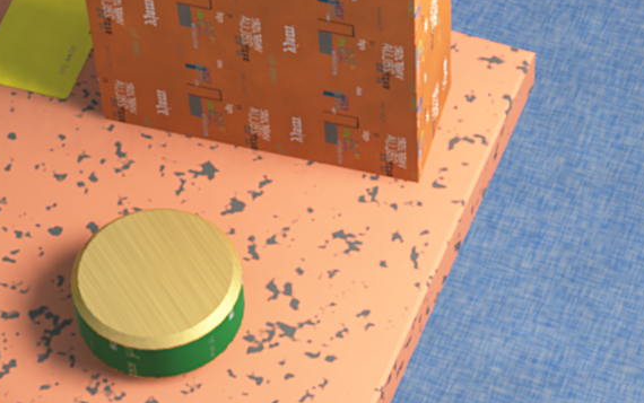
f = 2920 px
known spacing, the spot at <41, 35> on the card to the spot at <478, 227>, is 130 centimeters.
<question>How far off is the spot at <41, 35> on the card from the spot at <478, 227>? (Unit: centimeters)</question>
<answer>130</answer>
